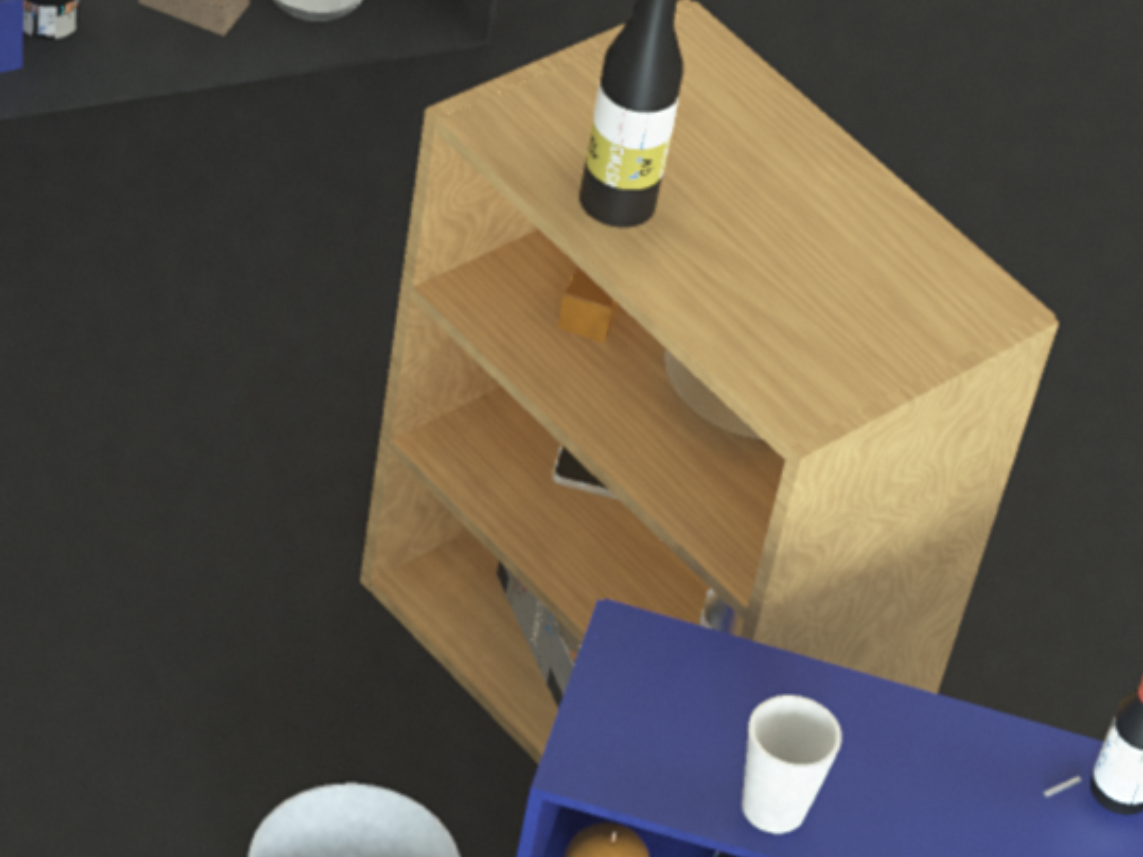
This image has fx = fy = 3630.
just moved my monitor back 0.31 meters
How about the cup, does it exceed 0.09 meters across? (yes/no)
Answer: No.
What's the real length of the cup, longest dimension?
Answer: Around 0.1 meters.
